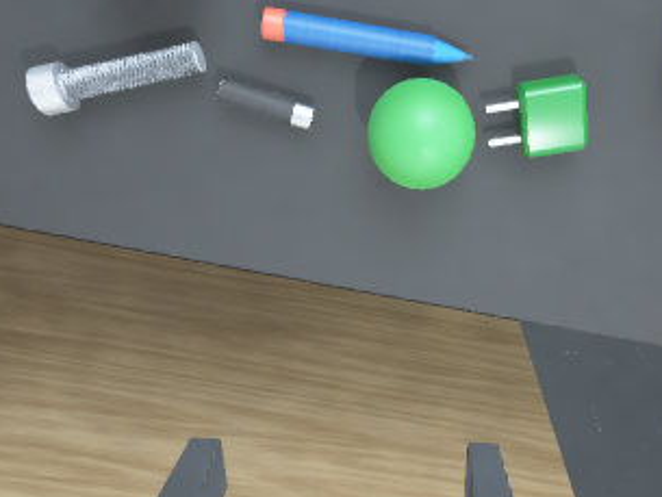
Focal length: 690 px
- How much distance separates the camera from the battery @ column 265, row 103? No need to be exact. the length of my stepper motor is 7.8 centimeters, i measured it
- Around 38 centimeters.
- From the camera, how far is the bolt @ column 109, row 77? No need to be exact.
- Around 38 centimeters.
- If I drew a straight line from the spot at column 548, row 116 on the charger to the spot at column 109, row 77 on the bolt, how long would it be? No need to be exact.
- Around 23 centimeters.
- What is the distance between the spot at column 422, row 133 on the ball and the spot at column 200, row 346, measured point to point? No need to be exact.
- Around 70 centimeters.
